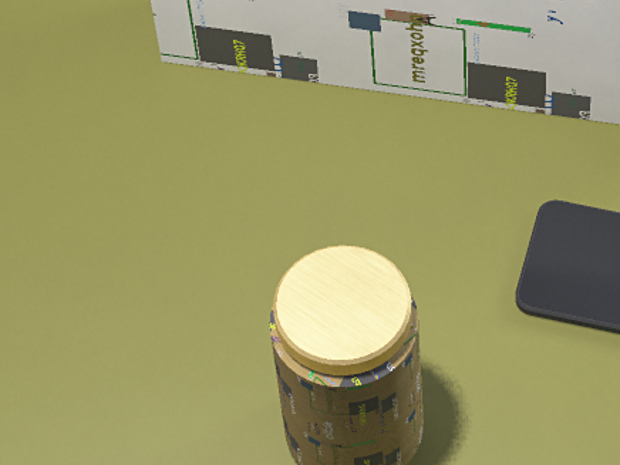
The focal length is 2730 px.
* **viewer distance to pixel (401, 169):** 1.64 meters
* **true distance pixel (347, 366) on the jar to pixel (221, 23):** 0.31 meters
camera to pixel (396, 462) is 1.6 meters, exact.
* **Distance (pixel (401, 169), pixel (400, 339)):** 0.25 meters
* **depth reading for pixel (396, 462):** 1.6 meters
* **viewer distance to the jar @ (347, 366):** 1.49 meters
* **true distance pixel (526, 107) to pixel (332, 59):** 0.13 meters
